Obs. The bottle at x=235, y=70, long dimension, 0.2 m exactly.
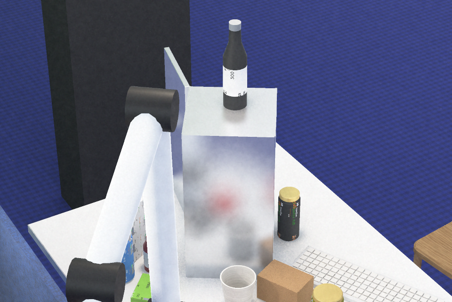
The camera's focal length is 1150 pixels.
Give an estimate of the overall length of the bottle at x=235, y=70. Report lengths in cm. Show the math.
Actual span = 20.0 cm (given)
So the length is 20.0 cm.
